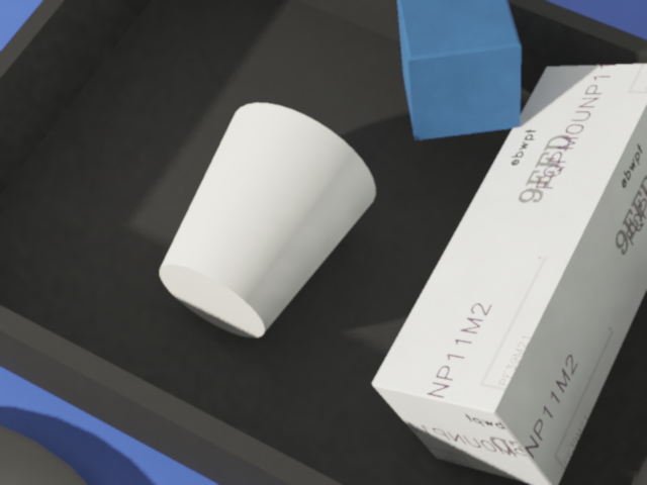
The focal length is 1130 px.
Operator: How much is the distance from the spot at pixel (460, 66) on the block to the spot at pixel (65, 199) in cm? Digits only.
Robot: 24
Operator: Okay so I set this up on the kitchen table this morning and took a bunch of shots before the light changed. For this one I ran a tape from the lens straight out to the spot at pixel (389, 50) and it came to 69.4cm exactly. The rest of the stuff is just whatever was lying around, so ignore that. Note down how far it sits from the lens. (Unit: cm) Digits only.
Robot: 69.4
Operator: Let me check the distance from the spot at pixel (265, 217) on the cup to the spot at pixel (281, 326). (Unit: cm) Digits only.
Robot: 8.1
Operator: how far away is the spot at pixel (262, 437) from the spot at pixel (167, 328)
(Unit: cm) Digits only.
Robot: 8
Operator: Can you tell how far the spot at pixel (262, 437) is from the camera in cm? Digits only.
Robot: 58
